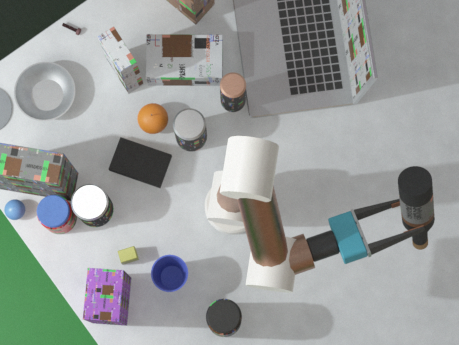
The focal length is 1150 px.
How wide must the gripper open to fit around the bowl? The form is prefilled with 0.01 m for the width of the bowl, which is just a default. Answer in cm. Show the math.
Distance ≈ 241.2 cm
Opposite edges: (14, 91), (75, 91)
Span in the image = 75 − 14 = 61 px
Actual span = distance × span in the image ÷ focal length = 241.2 × 61 ÷ 1150 = 12.8 cm
